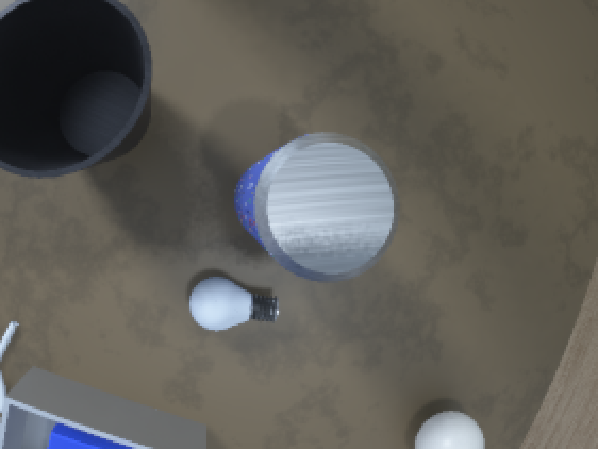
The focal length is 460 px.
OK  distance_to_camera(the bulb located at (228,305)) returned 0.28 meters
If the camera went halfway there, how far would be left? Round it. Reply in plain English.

That would be 0.14 meters.

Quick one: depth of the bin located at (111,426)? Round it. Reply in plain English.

That's 0.26 meters.

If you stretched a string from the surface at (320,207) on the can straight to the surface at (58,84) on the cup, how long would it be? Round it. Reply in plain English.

Straight line: 0.2 meters.

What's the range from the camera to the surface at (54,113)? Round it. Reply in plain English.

It's 0.27 meters away.

